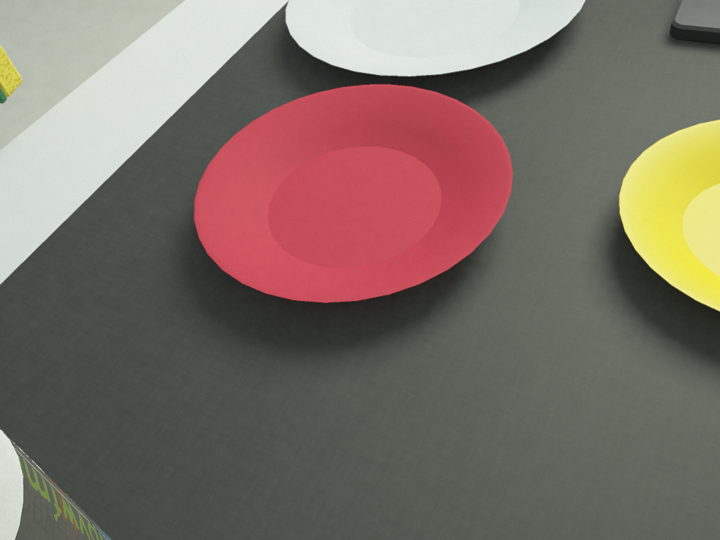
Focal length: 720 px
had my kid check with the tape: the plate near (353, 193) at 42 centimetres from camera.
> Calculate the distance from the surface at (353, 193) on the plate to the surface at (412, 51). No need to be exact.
15 centimetres
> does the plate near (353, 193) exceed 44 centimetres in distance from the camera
no
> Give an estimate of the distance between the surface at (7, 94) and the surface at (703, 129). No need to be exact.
44 centimetres
